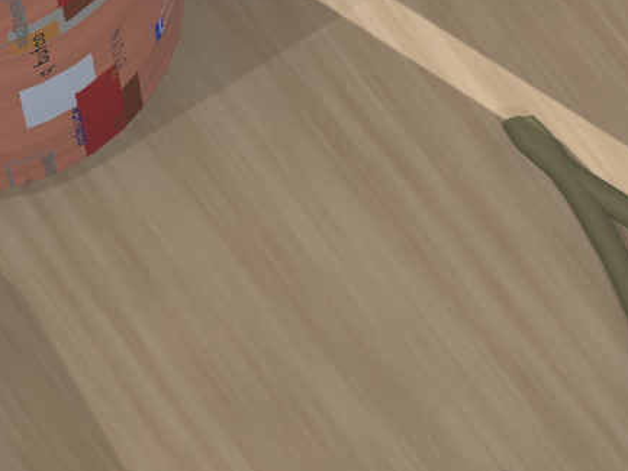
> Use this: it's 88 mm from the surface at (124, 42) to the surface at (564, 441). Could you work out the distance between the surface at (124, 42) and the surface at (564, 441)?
88 mm
